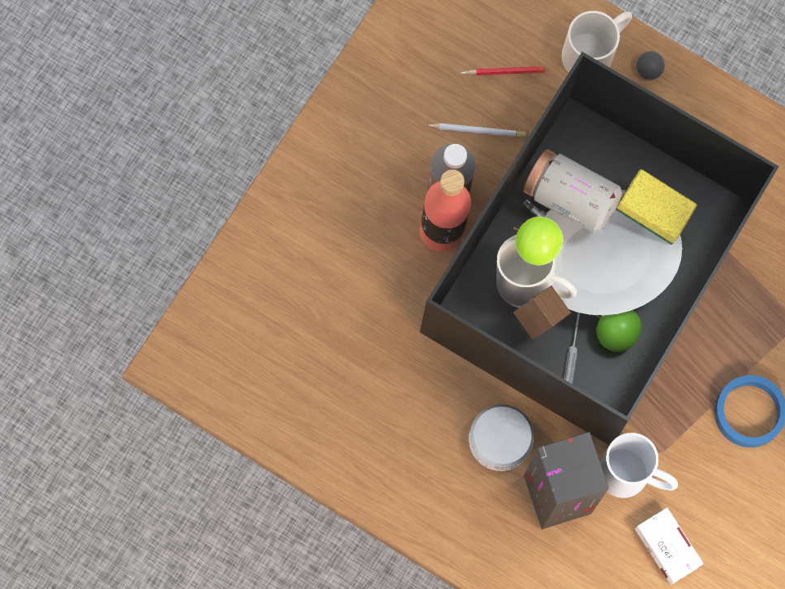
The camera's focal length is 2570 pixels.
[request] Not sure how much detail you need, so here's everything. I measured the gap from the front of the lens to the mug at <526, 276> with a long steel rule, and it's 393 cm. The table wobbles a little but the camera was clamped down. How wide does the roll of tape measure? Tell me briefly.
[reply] 11 cm
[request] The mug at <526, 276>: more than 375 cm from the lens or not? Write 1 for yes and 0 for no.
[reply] 1
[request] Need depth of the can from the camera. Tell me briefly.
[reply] Depth: 388 cm.
